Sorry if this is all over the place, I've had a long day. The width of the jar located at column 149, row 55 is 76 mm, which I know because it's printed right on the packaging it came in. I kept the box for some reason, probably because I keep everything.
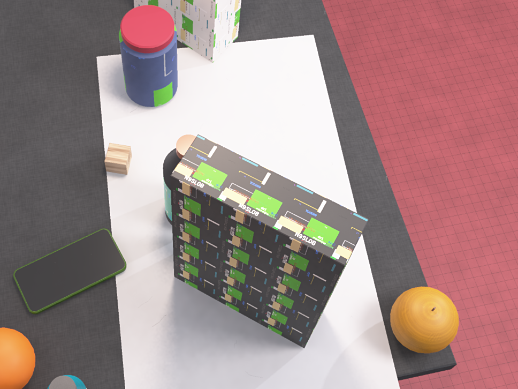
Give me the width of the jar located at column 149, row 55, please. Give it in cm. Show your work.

True size ≈ 7.6 cm (as stated)
Answer: 7.6 cm
